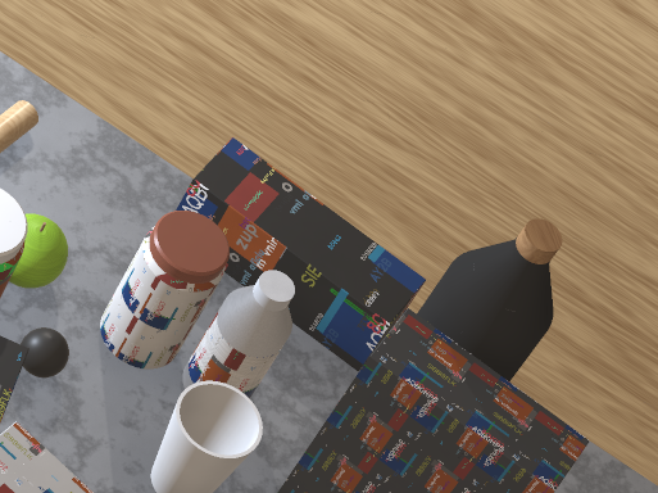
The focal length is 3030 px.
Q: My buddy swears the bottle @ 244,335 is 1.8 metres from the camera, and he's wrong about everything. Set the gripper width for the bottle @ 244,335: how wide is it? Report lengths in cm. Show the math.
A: Distance from the camera ≈ 237.3 cm
Edges: (213, 318), (276, 356)
Size in pixels = sqrt((276 - 213)^2 + (356 - 318)^2) = 74 px
Actual size = distance from the camera * size in pixels / focal length = 237.3 * 74 / 3030 = 5.8 cm
